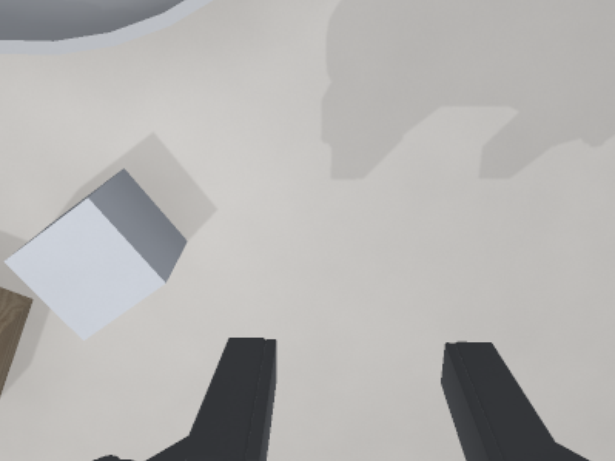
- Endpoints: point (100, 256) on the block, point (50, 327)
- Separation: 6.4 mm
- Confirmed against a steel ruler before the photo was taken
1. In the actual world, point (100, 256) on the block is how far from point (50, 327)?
I think there's been a mix-up: it looks like 6.4 centimeters, not 6.4 mm.
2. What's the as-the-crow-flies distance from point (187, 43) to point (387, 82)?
6.5 centimeters
